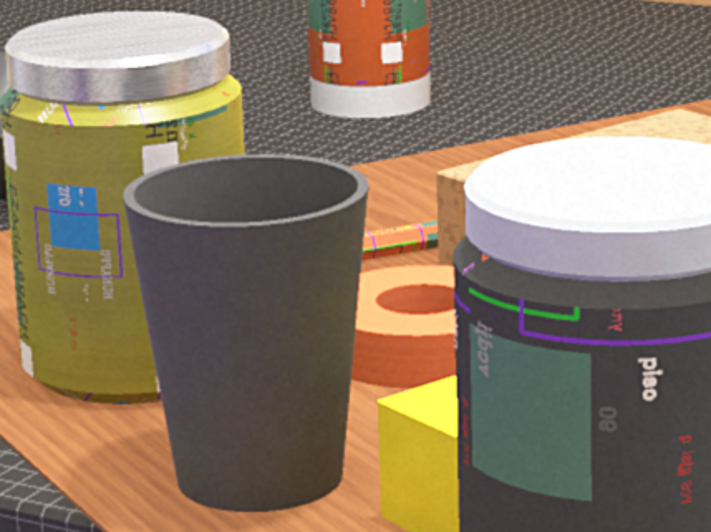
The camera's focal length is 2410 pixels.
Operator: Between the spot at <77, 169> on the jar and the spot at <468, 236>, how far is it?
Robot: Around 20.6 centimetres.
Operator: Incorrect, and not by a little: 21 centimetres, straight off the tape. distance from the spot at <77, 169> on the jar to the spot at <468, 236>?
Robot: No need to estimate: it's 21 centimetres.
